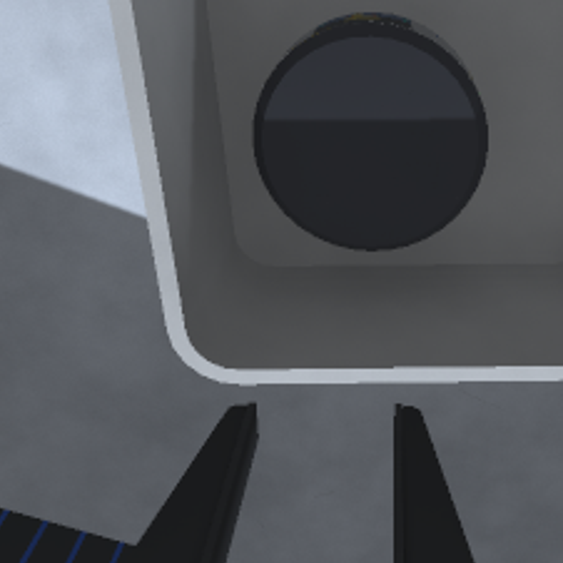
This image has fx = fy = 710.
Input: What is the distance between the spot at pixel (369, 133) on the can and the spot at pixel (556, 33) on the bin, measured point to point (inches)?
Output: I get 3.3 inches.
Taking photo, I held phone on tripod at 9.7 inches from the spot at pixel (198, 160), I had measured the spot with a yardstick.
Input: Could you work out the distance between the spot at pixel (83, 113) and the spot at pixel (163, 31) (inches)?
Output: It comes to 3.3 inches.
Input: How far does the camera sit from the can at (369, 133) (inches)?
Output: 9.3 inches.
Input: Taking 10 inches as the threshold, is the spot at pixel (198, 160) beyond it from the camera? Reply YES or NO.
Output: NO.
